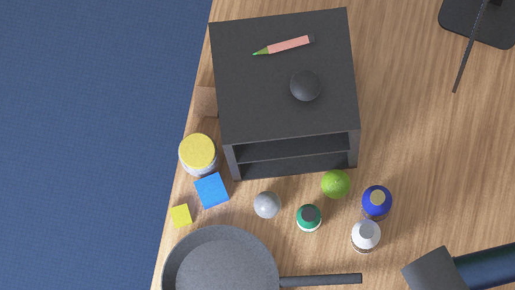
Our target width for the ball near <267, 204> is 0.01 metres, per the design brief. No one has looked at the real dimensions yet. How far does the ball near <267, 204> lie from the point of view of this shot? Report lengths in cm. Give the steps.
Physical span ≈ 5.6 cm
Edges: (257, 194), (277, 214)
Apparent span = sqrt((277 - 257)^2 + (214 - 194)^2) = 28 px
Focal length ≈ 2170 px
Depth = focal length * physical span / apparent span = 2170 * 5.6 / 28 = 434.0 cm
